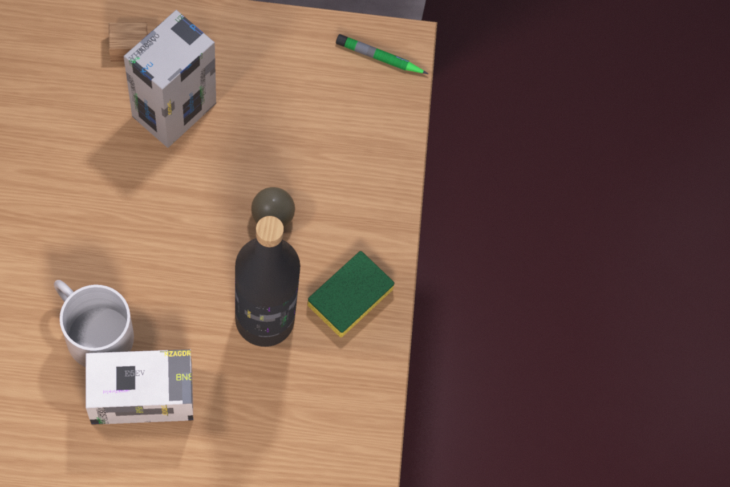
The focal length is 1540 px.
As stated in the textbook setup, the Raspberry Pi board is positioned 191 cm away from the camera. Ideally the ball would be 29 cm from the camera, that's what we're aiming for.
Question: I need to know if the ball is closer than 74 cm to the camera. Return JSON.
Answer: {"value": false}

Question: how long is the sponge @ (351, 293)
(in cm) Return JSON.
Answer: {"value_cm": 10}

